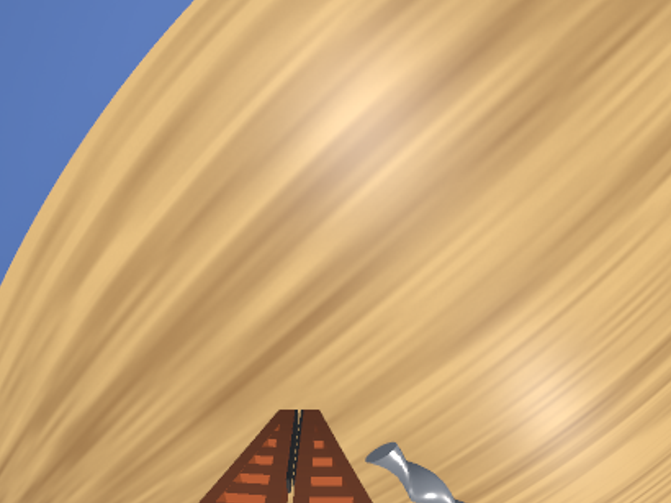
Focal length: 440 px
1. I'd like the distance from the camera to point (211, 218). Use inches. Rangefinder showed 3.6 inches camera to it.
3.6 inches.
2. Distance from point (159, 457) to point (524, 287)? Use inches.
Approx. 4.6 inches.
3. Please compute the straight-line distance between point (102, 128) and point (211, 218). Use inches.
Approx. 1.3 inches.
